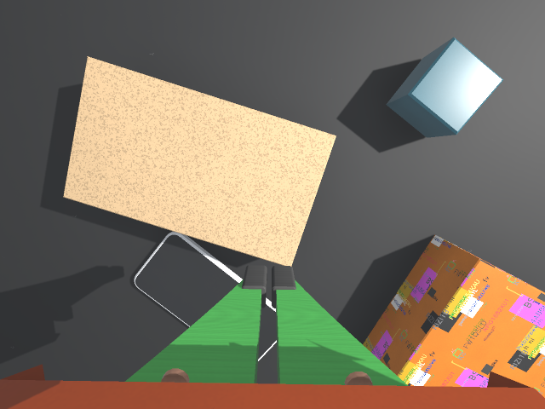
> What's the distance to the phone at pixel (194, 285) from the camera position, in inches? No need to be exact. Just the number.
10
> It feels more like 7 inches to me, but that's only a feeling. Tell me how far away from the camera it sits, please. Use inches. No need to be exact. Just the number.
10
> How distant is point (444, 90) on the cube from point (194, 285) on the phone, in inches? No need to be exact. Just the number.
10
